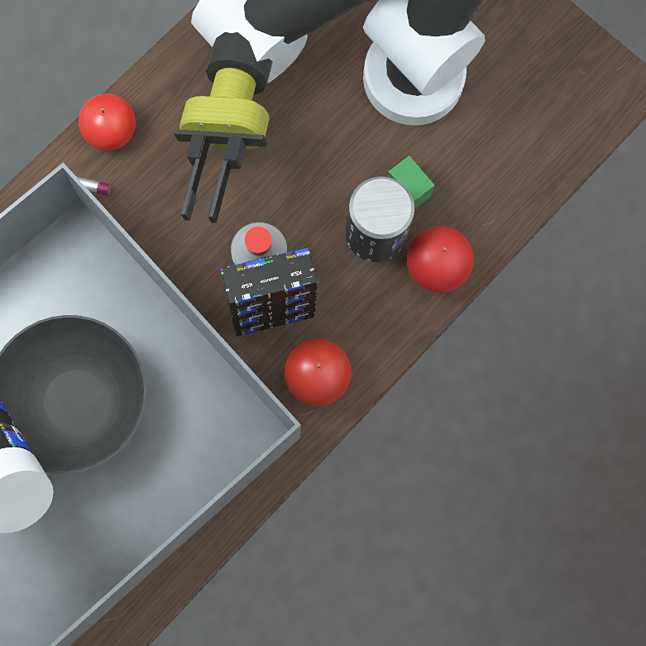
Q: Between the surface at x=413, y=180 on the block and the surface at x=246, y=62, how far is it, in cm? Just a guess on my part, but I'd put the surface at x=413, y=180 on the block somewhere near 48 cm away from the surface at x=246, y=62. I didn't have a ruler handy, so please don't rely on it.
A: 24 cm.
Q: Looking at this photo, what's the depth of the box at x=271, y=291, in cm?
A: 128 cm.
